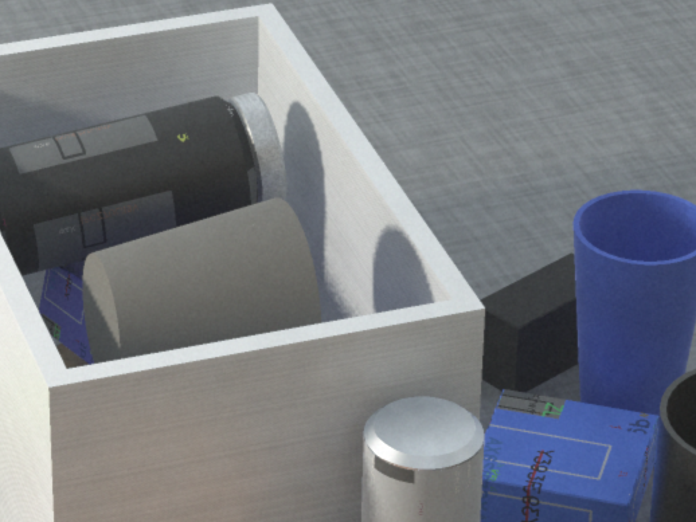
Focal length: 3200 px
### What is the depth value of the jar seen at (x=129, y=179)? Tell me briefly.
The jar seen at (x=129, y=179) sits about 1.55 meters away.

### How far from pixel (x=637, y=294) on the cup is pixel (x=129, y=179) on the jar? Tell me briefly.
Straight line: 0.25 meters.

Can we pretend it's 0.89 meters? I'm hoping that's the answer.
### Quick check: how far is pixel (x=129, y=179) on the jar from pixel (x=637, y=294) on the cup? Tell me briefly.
Estimated: 0.25 meters.

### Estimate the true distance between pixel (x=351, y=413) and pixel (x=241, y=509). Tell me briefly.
That's roughly 0.07 meters.

